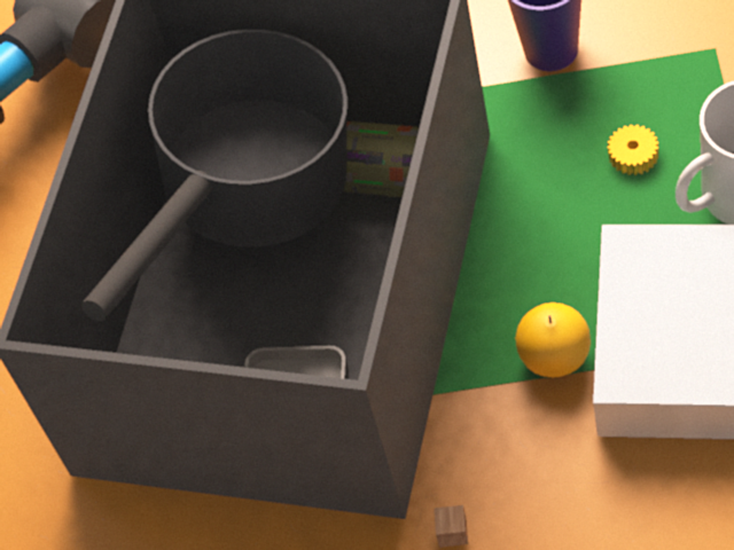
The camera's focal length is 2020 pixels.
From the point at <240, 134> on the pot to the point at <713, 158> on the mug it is 0.42m.
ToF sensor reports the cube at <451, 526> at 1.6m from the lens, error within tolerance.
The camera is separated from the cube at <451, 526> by 1.6m.
